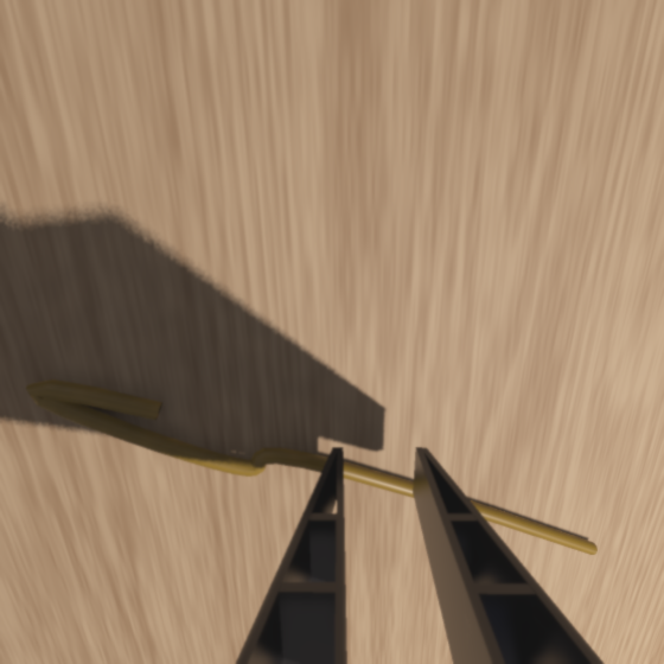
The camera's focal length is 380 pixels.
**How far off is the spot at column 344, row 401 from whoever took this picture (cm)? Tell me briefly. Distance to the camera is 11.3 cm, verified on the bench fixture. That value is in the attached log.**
Depth: 11.3cm.

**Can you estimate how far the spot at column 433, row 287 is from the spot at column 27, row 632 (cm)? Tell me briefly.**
I get 16.6cm.

